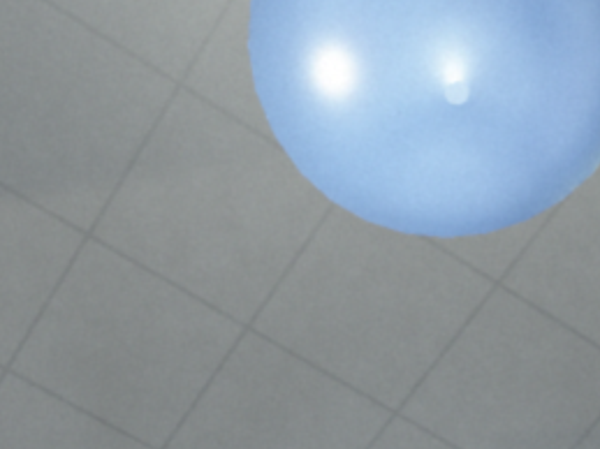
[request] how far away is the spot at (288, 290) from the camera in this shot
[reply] Roughly 157 millimetres.
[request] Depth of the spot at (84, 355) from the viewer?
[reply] Estimated at 164 millimetres.
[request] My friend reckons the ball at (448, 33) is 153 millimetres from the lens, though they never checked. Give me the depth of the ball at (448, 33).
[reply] Estimated at 99 millimetres.
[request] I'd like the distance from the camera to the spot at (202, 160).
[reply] Depth: 151 millimetres.
